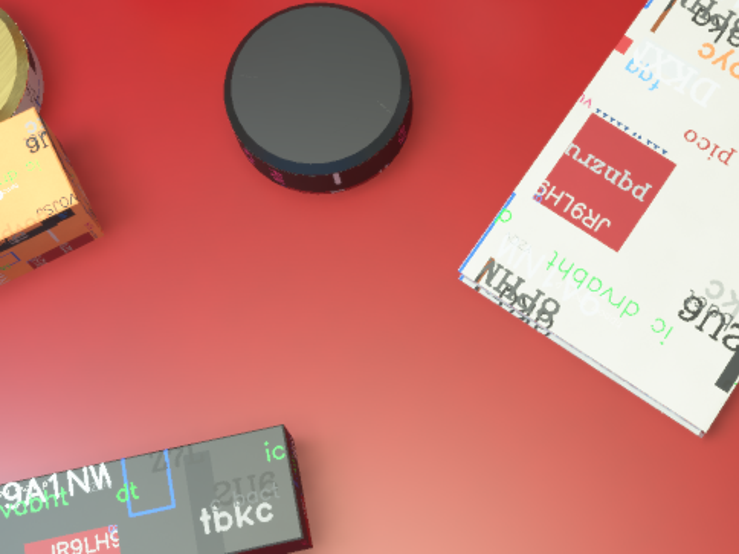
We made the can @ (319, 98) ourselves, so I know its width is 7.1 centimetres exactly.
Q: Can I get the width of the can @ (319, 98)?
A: Based on your figure, 7.1 centimetres.
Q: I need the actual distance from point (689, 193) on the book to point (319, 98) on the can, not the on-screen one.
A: I get 14.8 centimetres.
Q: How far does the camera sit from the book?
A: 62.1 centimetres from the camera.
